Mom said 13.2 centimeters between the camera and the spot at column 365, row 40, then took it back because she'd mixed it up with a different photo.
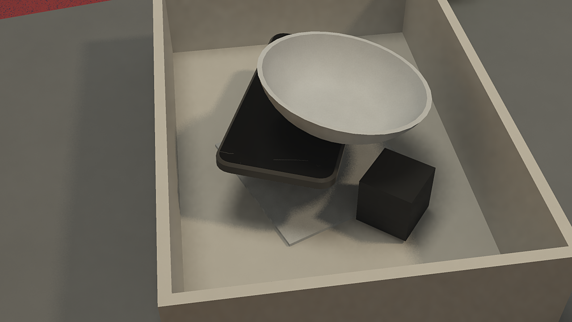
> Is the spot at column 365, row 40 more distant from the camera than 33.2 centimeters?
Yes.
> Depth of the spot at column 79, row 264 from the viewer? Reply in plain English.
The depth is 43.8 centimeters.
